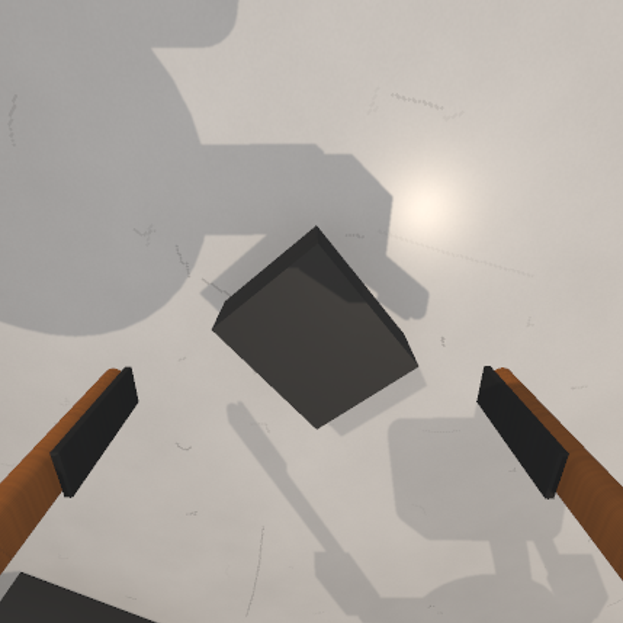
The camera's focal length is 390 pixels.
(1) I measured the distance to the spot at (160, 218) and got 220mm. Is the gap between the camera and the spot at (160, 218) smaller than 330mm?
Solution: yes
